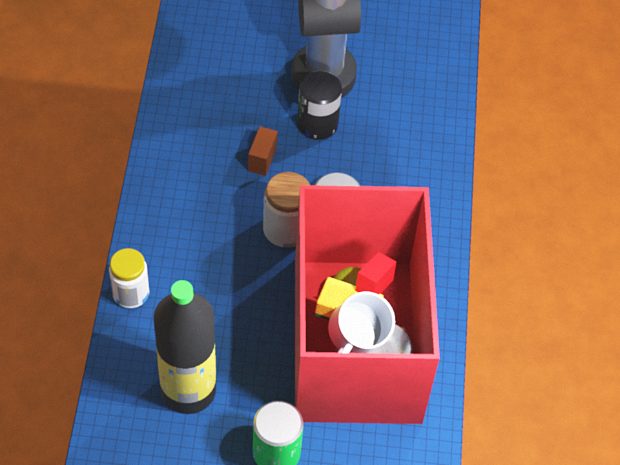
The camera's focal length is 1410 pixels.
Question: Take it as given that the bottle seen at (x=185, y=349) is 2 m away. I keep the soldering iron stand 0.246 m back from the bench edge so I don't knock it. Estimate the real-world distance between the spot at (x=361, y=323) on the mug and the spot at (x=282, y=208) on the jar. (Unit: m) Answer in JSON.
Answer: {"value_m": 0.25}

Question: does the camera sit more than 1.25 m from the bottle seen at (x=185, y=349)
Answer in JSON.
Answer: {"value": true}

